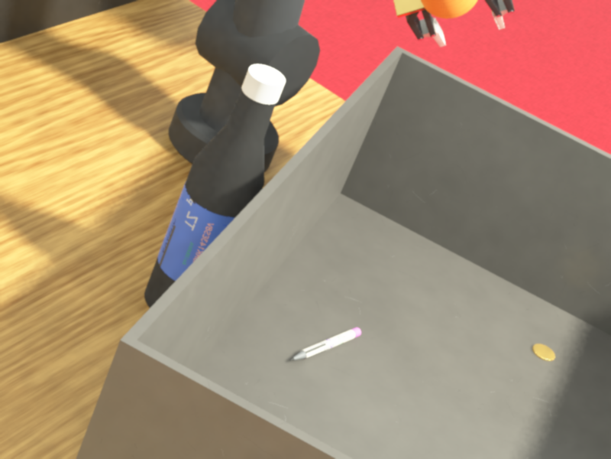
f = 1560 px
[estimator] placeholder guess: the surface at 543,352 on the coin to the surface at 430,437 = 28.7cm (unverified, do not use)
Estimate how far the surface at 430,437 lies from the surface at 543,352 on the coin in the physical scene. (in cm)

20.9cm

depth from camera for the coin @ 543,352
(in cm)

145.7cm

